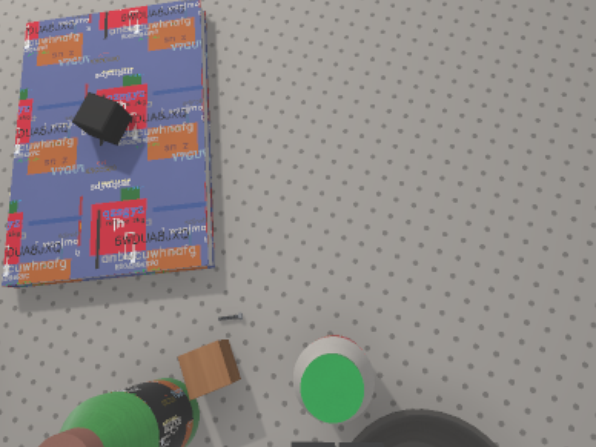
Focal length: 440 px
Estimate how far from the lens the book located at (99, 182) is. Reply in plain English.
359 mm or so.
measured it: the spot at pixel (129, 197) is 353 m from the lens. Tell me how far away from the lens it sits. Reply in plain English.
It looks closer to 353 mm, so I'd double-check that 353 m.
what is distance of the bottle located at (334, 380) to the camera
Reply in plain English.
It's 212 mm away.
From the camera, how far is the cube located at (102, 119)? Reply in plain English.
Close to 340 mm.
